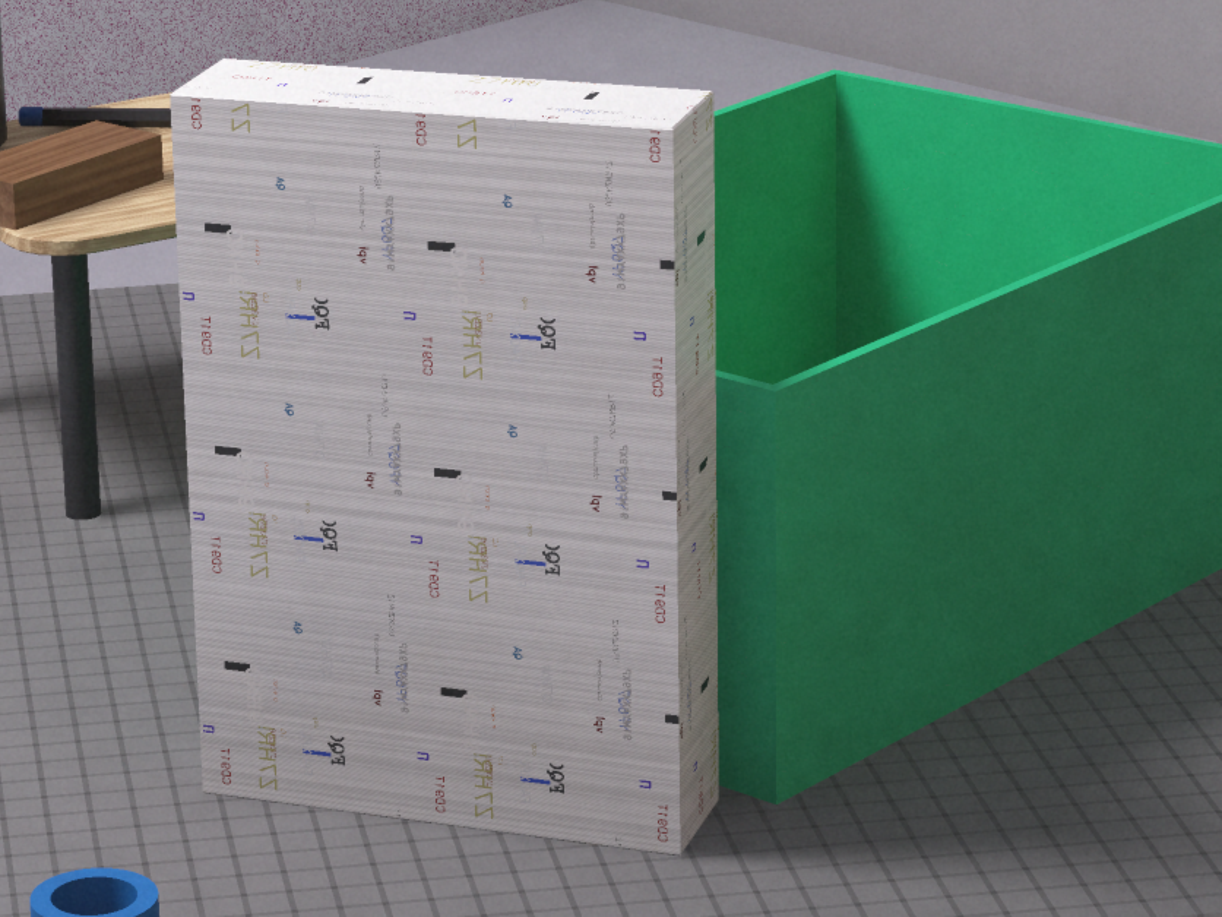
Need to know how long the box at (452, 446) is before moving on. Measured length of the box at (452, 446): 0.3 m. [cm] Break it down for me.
Real span ≈ 30.0 cm (from the question)
So the length is 30.0 cm.
